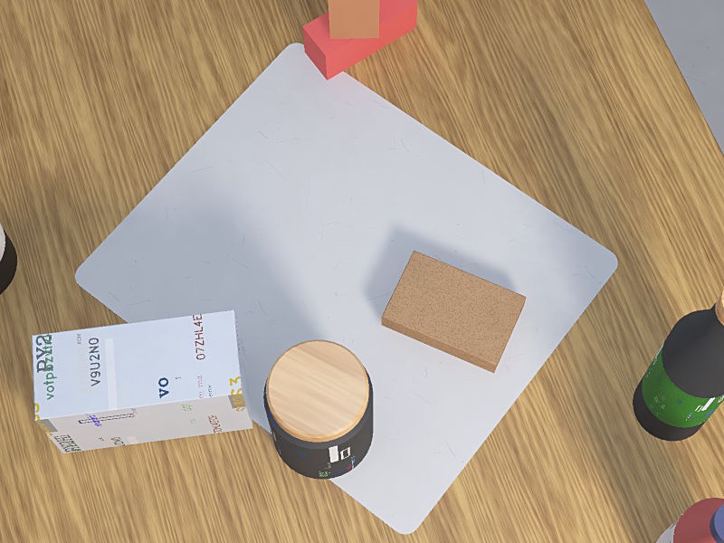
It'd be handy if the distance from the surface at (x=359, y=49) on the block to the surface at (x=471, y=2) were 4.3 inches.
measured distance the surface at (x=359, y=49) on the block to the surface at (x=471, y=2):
4.9 inches
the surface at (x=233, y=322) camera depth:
38.5 inches
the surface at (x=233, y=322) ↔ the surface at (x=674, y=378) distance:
12.9 inches
